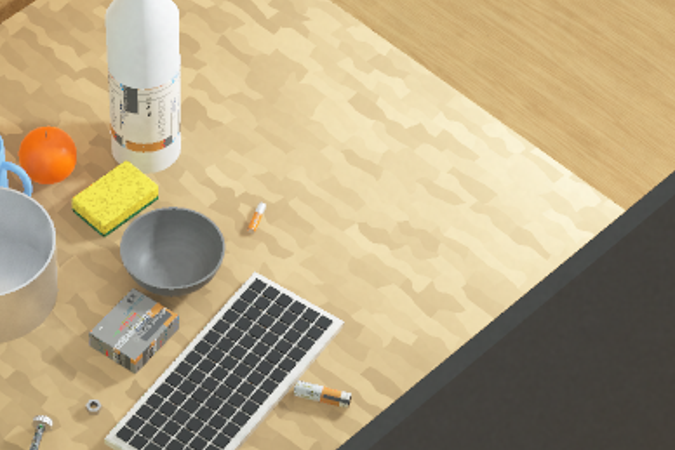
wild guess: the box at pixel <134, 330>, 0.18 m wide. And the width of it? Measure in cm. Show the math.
Distance from the camera ≈ 260.7 cm
Edge pixels: (109, 356), (158, 304)
Size in pixels = √((158 - 109)² + (356 - 304)²) = 71 px
Focal length ≈ 2200 px
Physical size = distance from the camera · size in pixels / focal length = 260.7 · 71 / 2200 = 8.4 cm
